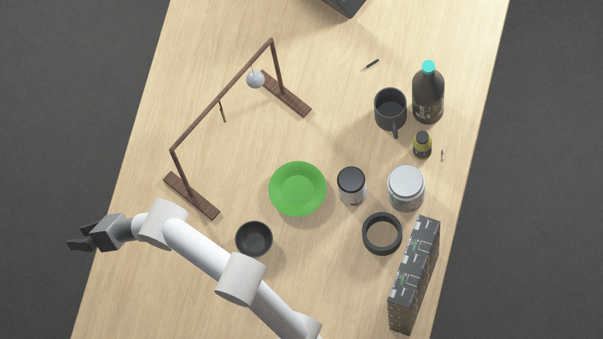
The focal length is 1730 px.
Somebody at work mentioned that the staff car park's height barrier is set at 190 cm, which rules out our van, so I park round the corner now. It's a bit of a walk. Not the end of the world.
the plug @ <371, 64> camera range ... 423 cm.
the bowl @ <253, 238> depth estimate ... 412 cm.
